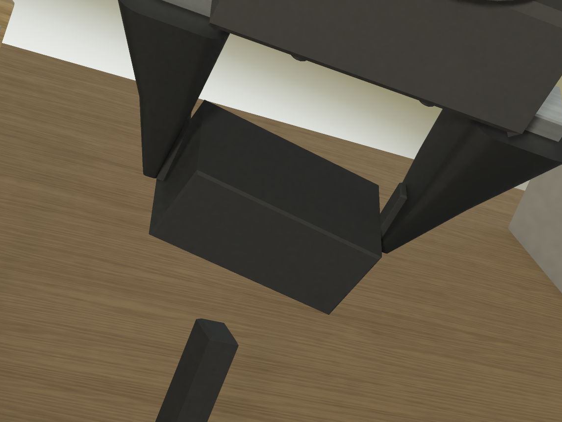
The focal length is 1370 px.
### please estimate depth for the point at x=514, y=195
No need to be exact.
I'd say 231 in.

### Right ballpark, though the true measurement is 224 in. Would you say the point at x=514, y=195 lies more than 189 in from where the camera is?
yes

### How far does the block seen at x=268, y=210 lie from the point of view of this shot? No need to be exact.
14 in.

